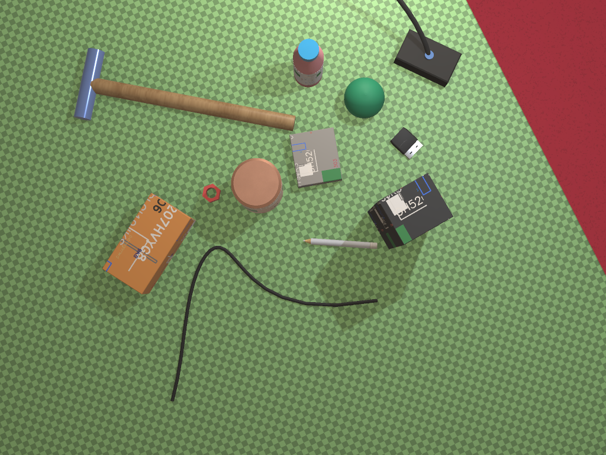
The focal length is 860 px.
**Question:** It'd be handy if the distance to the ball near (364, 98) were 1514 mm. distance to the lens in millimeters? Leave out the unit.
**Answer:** 1303

